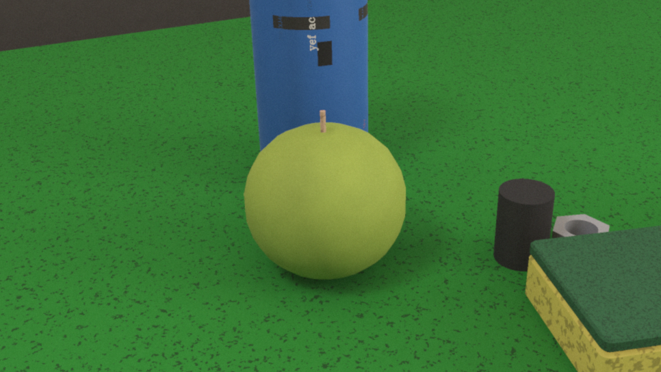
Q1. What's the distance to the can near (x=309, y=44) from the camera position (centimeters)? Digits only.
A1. 40.2

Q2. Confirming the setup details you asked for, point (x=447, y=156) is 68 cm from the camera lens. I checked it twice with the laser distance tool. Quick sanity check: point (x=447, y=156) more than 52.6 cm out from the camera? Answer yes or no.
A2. Yes.

